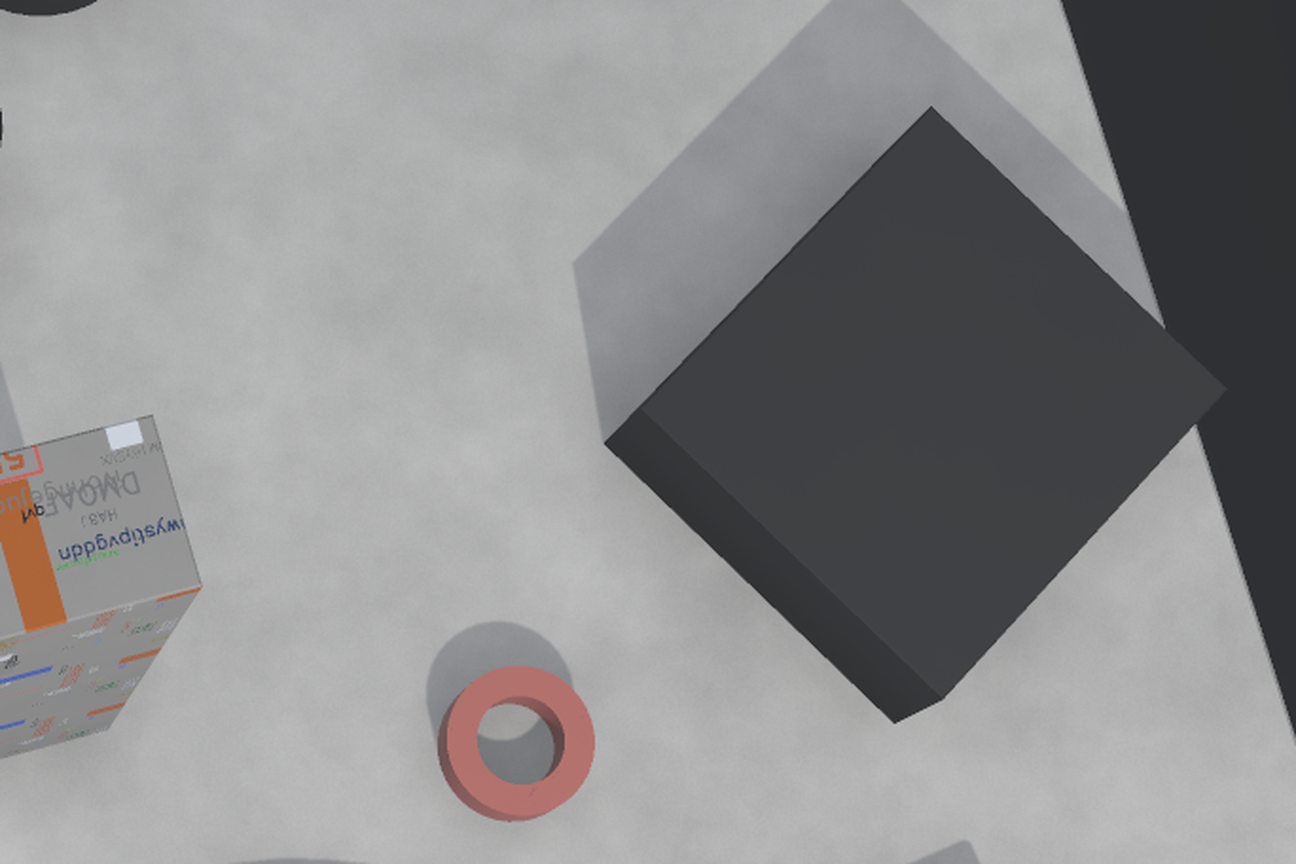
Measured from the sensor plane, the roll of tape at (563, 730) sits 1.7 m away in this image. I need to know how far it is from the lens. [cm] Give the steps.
Depth = 170.0 cm (from the question)
So the depth is 170.0 cm.
